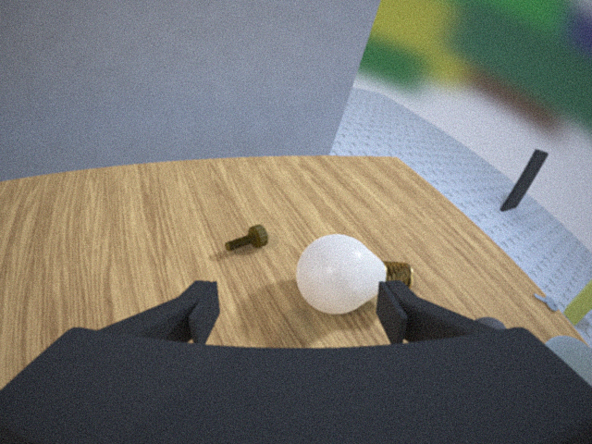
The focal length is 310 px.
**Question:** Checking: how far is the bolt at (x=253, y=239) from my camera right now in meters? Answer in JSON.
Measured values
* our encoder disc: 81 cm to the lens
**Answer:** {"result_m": 0.249}

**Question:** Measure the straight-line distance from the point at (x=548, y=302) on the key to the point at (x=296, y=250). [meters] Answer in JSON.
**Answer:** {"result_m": 0.333}

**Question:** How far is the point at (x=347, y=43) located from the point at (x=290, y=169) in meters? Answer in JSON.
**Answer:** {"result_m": 0.339}

